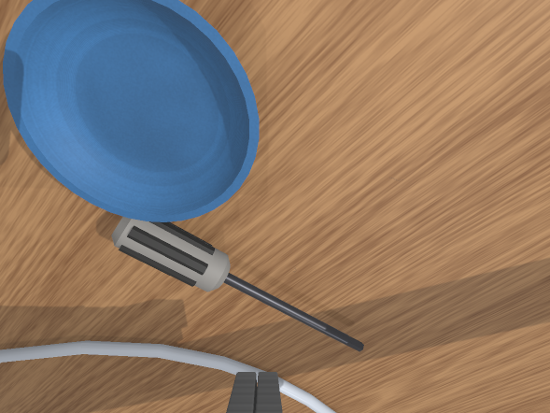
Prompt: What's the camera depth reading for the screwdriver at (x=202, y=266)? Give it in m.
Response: Relative to the camera, the screwdriver at (x=202, y=266) sits at a depth of 0.143 meters.

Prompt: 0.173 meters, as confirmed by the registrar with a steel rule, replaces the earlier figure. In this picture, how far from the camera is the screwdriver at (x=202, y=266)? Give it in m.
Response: The z-distance from the camera to the screwdriver at (x=202, y=266) is 0.173 meters.

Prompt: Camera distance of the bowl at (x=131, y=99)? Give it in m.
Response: Seen from the camera, the bowl at (x=131, y=99) lies at a depth of 0.144 meters.

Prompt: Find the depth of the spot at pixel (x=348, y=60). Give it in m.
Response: Seen from the camera, the spot at pixel (x=348, y=60) lies at a depth of 0.135 meters.

